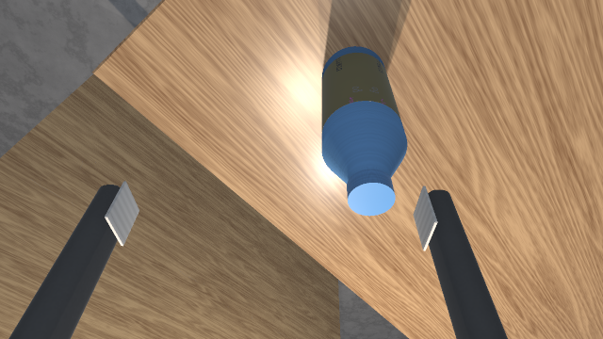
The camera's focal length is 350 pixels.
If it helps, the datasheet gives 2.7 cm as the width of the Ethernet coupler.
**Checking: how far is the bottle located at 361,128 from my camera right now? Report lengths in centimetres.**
24.2

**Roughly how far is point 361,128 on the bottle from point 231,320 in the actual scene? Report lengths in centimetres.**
64.9

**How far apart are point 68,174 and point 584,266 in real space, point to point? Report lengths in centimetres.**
84.5

